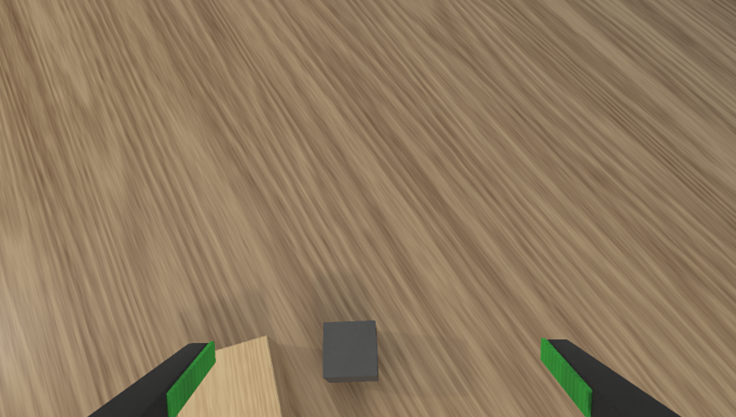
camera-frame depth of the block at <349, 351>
It's about 28.3 centimeters away.
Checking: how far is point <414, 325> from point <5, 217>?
I'd say 33.9 centimeters.
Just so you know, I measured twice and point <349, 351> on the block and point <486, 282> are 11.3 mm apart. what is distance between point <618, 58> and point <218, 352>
Estimated: 41.1 centimeters.
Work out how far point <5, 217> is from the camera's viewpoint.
It's roughly 37.3 centimeters from the lens.
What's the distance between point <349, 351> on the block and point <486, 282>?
11.3 mm can't be right. It looks like about 11.3 centimeters.
